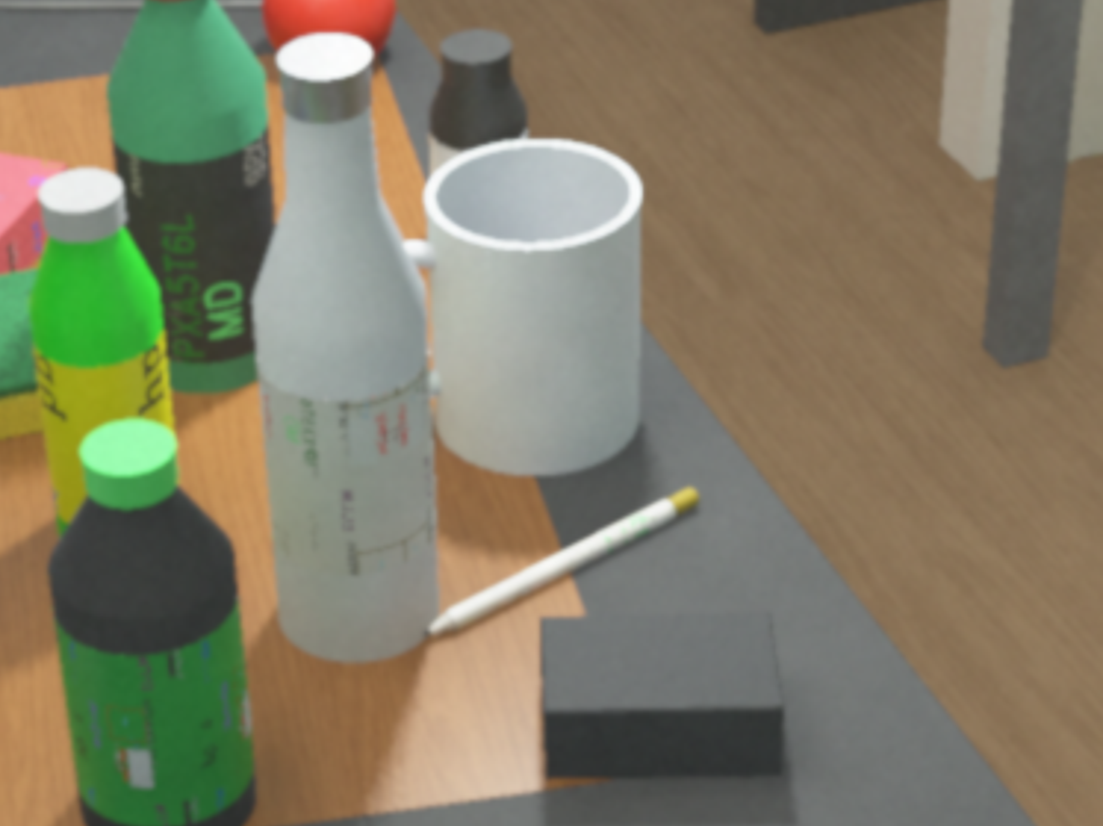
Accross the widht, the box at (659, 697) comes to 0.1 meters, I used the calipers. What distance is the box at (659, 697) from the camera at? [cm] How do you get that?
Actual size = 10.0 cm (given)
Opposite edges: (544, 698), (780, 693)
Size in pixels = sqrt((780 - 544)^2 + (698 - 693)^2) = 236 px
Focal length ≈ 2960 px
Depth = focal length * actual size / size in pixels = 2960 * 10.0 / 236 = 125.4 cm
